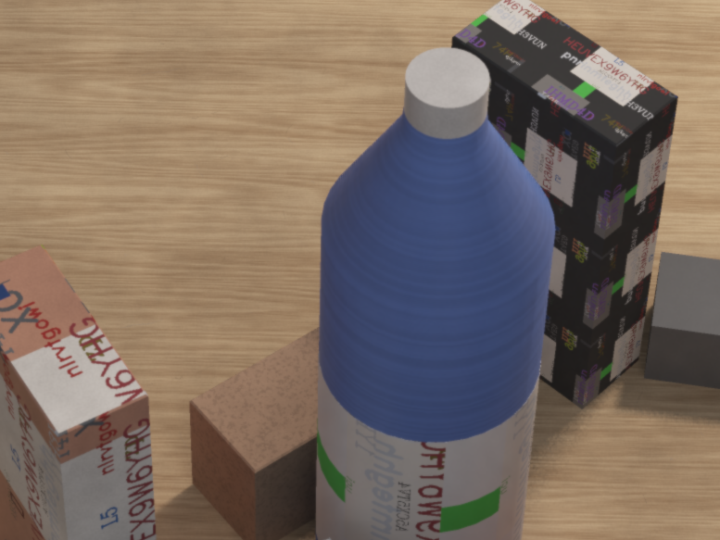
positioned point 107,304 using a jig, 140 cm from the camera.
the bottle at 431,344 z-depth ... 110.1 cm.
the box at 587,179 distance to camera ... 125.3 cm.
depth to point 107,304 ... 140 cm.
